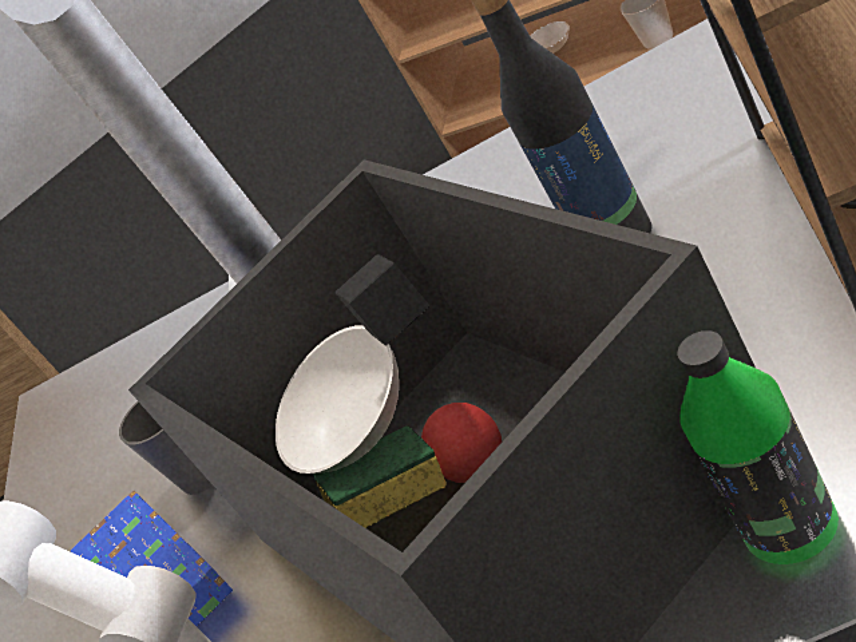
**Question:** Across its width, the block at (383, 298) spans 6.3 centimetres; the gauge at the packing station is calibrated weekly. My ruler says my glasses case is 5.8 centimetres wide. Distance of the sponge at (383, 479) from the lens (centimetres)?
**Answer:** ~128.7 centimeters.

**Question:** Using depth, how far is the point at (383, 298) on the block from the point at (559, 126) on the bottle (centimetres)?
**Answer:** ~29.7 centimeters.

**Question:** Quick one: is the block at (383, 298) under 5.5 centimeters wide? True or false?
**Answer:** False.

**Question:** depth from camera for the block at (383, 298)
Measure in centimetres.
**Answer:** ~127.8 centimeters.

